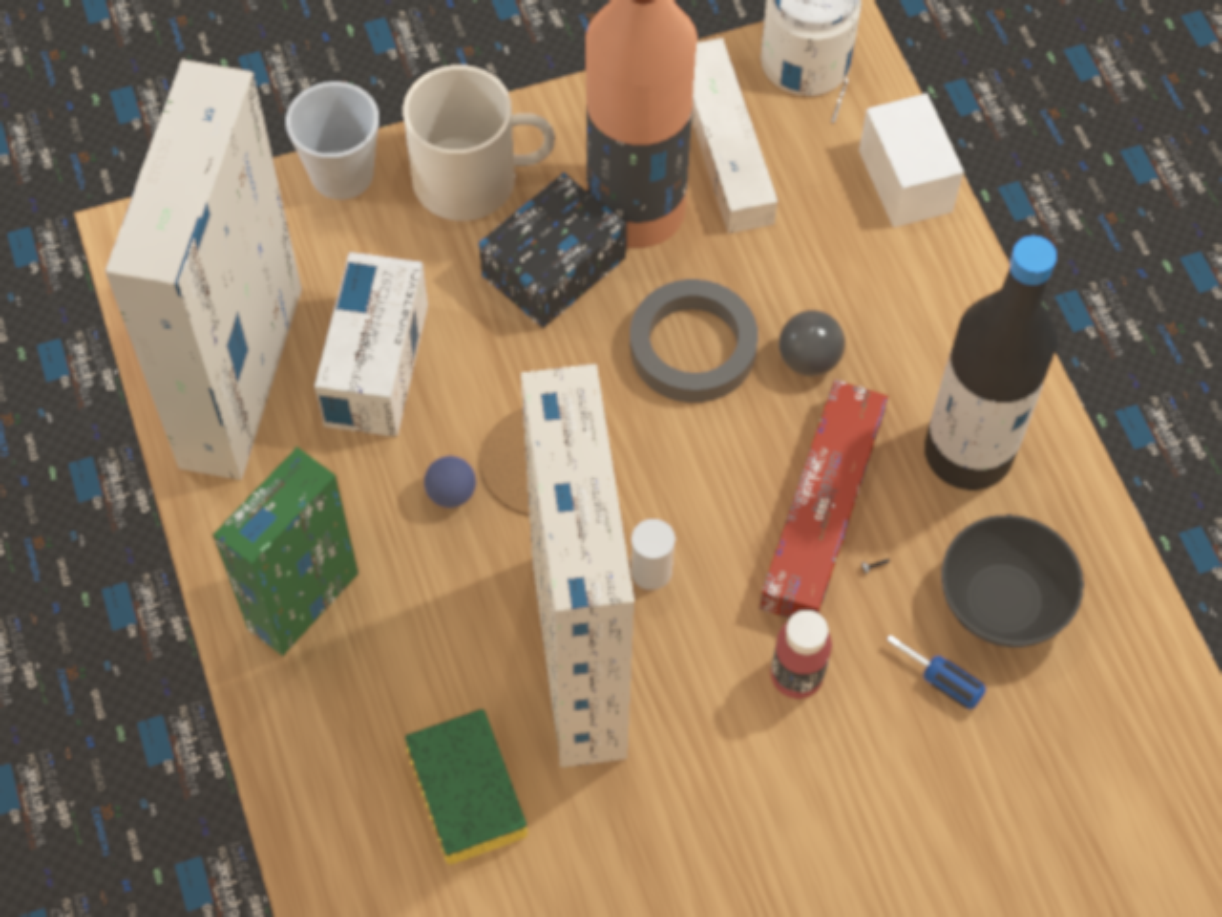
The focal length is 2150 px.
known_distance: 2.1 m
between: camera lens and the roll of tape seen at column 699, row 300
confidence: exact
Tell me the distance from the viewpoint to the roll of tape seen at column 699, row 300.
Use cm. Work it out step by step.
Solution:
Depth ≈ 210.0 cm (from the question)
There's nothing to calculate: the depth is 210.0 cm.
